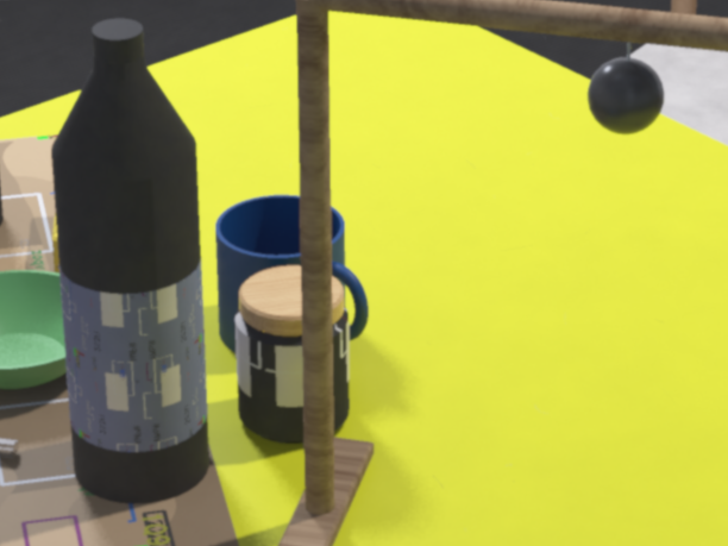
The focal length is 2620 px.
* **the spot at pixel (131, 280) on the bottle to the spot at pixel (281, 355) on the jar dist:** 0.5 ft
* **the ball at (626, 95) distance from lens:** 4.7 ft
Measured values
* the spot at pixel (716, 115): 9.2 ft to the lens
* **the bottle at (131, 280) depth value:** 5.2 ft
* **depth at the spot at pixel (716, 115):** 9.2 ft
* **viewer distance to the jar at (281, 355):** 5.5 ft
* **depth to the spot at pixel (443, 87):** 7.2 ft
